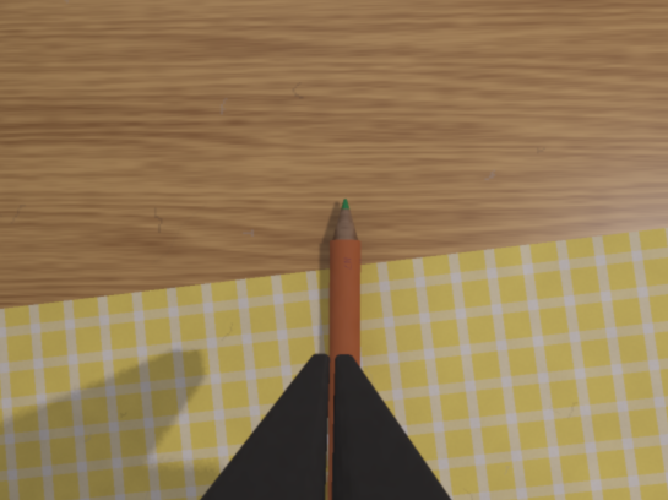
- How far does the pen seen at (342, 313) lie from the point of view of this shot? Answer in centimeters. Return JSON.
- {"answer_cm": 20.6}
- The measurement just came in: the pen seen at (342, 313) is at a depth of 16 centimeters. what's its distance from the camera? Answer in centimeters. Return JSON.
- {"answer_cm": 16}
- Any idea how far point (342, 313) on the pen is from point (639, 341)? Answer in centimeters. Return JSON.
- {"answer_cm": 7.6}
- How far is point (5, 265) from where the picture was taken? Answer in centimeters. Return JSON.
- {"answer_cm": 17.6}
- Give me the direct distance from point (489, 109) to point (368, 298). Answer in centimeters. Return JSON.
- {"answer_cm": 5.9}
